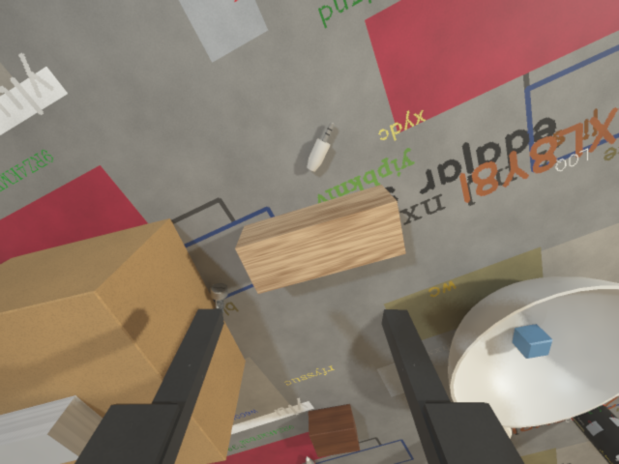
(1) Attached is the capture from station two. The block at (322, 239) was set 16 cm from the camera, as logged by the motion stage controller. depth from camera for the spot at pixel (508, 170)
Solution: 17.8 cm
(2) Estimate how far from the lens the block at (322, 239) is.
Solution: 16 cm
